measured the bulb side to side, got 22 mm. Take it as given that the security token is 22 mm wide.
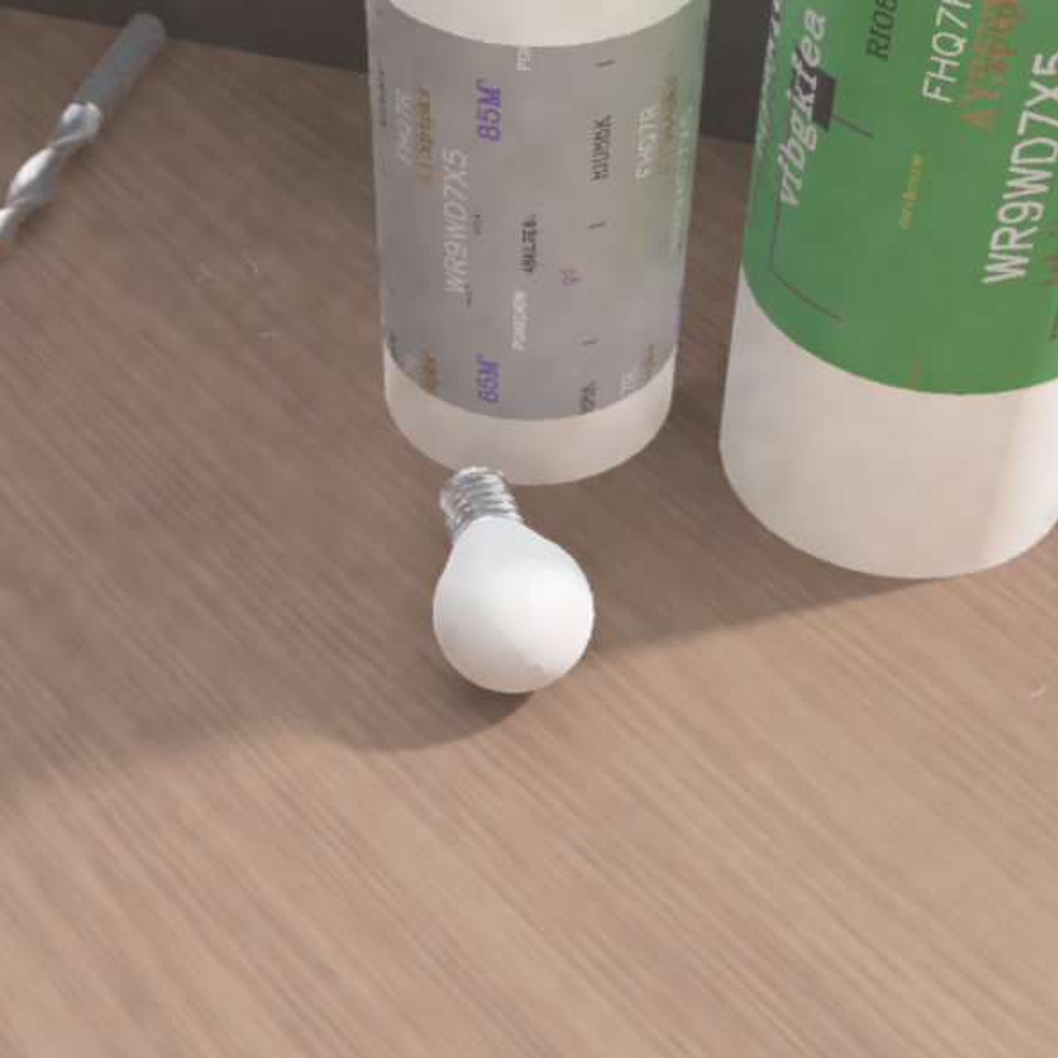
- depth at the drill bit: 401 mm
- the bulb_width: 22 mm
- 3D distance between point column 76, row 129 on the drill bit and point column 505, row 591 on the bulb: 165 mm
